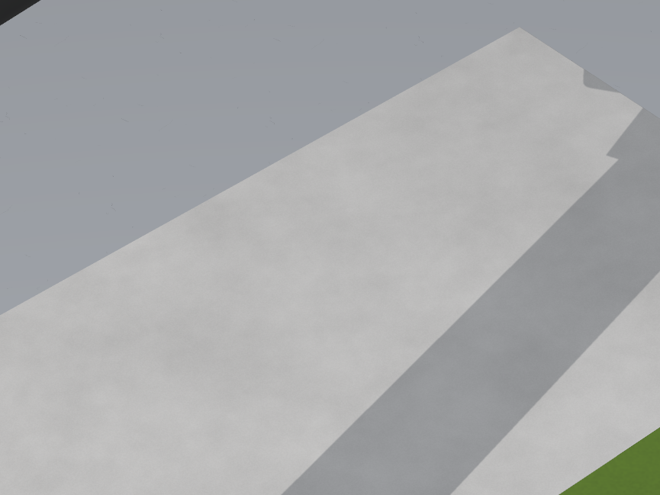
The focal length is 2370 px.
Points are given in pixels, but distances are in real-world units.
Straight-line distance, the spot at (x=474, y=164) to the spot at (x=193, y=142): 1.3 metres.
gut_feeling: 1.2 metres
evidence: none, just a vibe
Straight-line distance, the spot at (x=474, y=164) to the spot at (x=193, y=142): 1.3 metres.
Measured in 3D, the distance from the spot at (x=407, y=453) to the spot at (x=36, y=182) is 1.5 metres.
